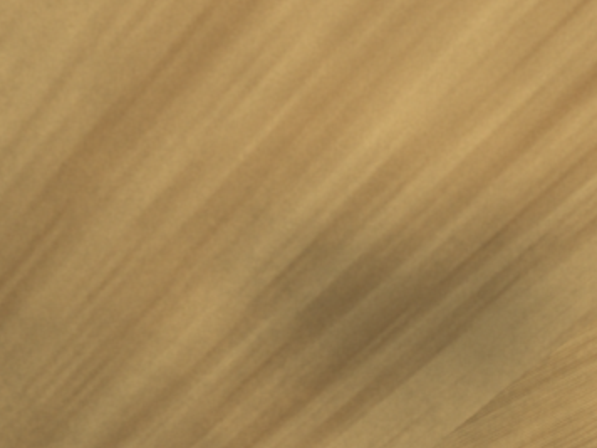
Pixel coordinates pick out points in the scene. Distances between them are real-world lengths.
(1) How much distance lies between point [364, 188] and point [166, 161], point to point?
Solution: The distance from point [364, 188] to point [166, 161] is 4.2 cm.
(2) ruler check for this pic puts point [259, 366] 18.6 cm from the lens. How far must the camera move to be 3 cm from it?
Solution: That would be 15.6 cm.
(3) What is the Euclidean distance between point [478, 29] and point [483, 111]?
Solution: A string stretched from point [478, 29] to point [483, 111] would measure 1.8 cm.
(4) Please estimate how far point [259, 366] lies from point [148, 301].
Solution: From point [259, 366] to point [148, 301] it is 3.4 cm.
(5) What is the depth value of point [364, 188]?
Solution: In camera coordinates, point [364, 188] has a depth of 16.1 cm.
